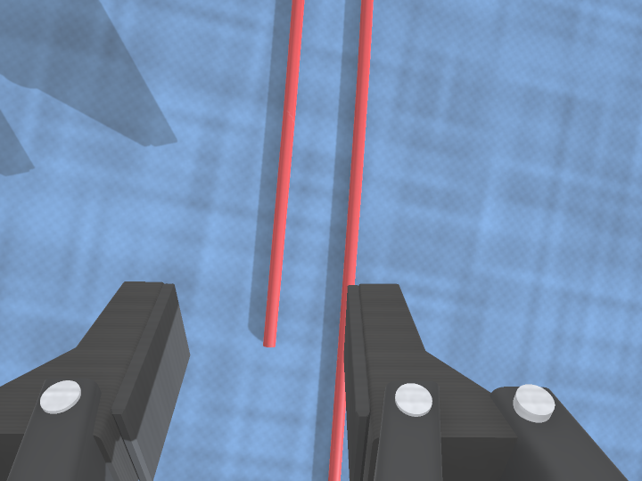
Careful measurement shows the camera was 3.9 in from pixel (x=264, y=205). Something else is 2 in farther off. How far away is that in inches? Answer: 5.9
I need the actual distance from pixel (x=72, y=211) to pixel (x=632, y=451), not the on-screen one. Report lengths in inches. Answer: 5.3
